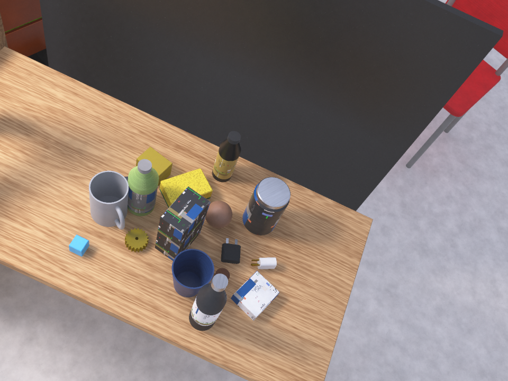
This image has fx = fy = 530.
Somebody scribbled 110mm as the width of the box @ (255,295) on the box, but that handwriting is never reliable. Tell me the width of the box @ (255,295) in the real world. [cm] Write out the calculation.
Depth: about 121.6 cm
Edge pixels: (242, 309), (268, 281)
Apparent size = sqrt((268 - 242)^2 + (309 - 281)^2) = 38 px
Actual size = depth * apparent size / focal length = 121.6 * 38 / 530 = 8.7 cm
